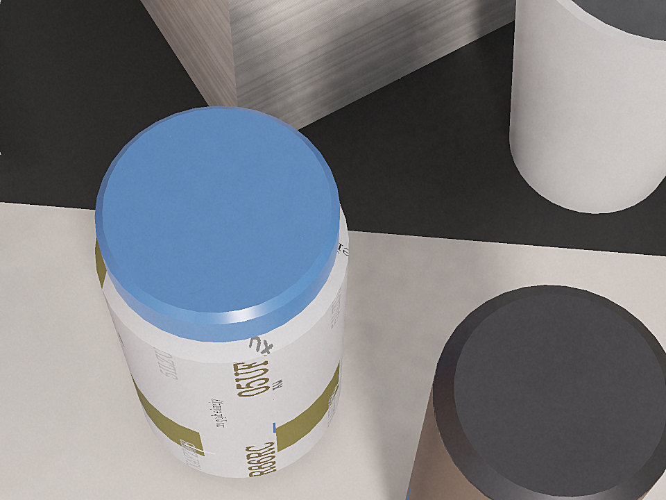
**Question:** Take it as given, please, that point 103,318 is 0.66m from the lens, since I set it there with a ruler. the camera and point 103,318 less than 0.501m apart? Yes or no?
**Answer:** No.

